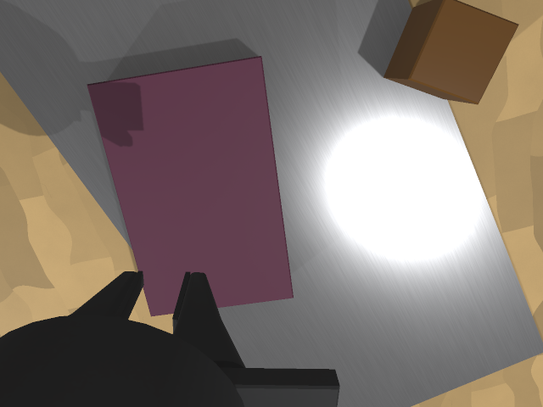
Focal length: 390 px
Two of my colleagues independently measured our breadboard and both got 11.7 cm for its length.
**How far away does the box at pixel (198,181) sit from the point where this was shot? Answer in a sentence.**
Relative to the camera, the box at pixel (198,181) sits at a depth of 24 cm.

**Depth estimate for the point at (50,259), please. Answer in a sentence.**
The range from the camera to the point at (50,259) is 28.7 cm.

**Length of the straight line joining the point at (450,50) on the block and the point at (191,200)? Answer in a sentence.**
The distance from the point at (450,50) on the block to the point at (191,200) is 16.9 cm.

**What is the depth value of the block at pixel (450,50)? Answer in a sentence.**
The range from the camera to the block at pixel (450,50) is 21.3 cm.

